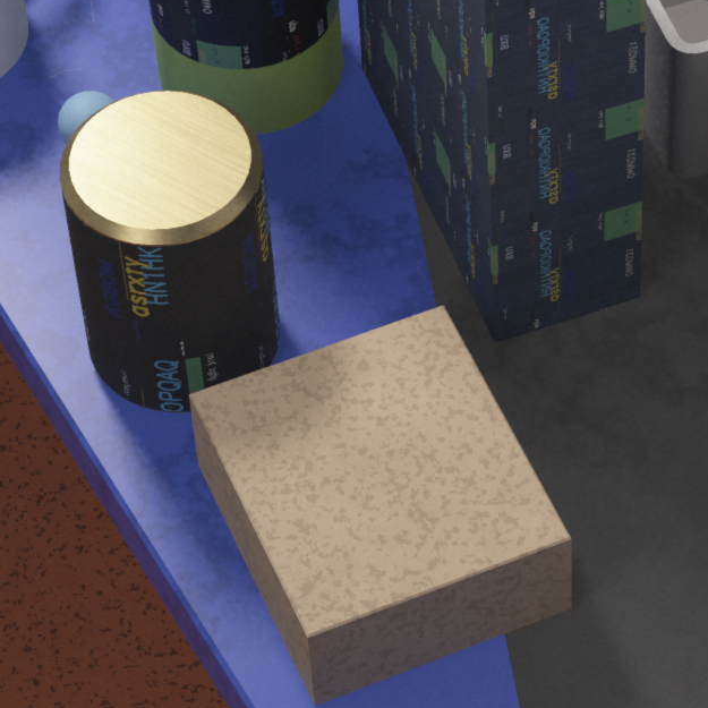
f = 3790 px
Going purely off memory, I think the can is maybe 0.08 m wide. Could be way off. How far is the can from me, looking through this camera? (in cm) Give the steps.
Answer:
Actual span ~ 7.2 cm
Endpoints: (75, 267), (270, 235)
Span in the image = sqrt((270 - 75)**2 + (267 - 235)**2) = 198 px
Distance from the camera = focal length * actual span / span in the image = 3790 * 7.2 / 198 = 137.8 cm
